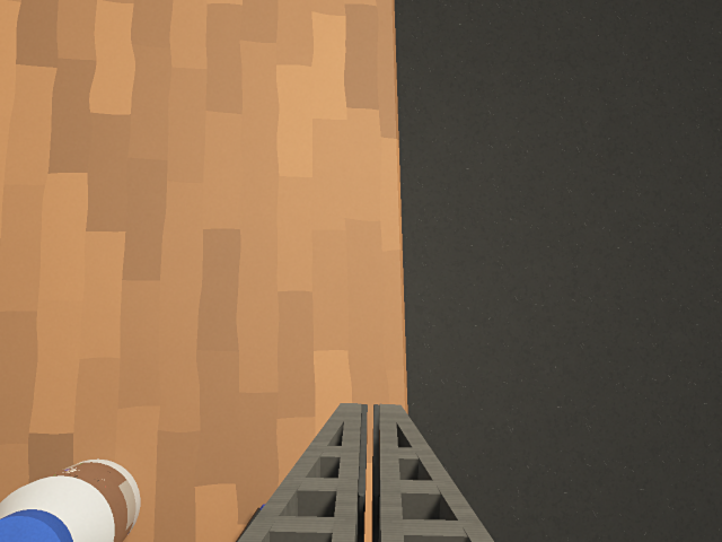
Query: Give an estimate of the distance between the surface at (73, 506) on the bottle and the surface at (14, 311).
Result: approx 13.3 cm
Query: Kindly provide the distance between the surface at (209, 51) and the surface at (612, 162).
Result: I'd say 126.4 cm.
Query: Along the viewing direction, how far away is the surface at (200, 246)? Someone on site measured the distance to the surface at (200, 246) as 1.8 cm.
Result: Roughly 35 cm. The 1.8 cm figure must have the wrong number or unit.
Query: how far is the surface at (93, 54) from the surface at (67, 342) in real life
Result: My estimate is 15.6 cm.
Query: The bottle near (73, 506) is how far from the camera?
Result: It's roughly 23.5 cm from the lens.
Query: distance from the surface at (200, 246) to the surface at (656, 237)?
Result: That's roughly 131.3 cm.
